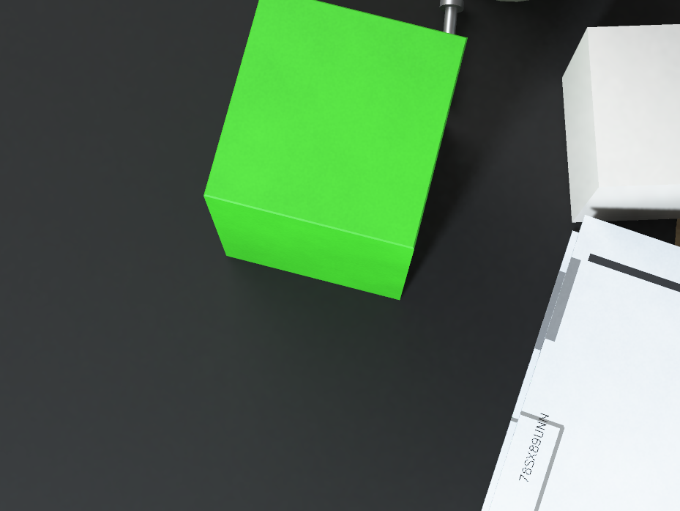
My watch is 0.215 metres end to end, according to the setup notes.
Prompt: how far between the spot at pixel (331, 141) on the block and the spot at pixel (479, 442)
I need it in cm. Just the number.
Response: 11.7

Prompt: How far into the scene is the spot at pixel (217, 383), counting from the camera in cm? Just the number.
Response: 44.2

